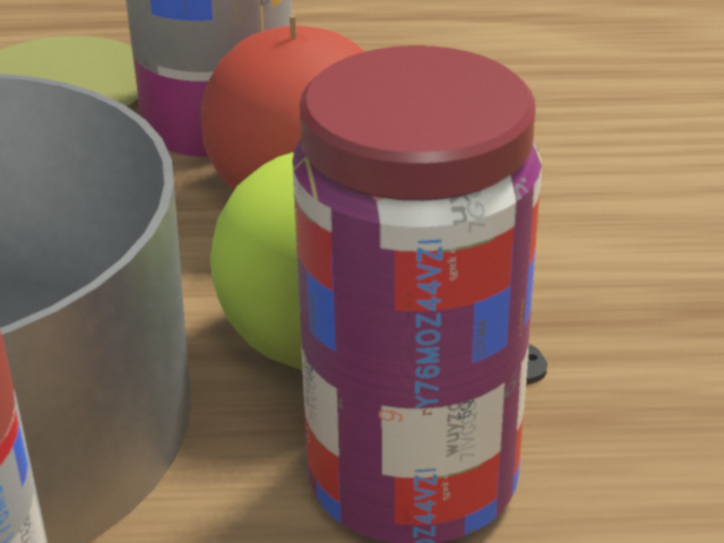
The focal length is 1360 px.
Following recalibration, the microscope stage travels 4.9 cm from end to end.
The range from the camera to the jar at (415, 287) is 37.1 cm.
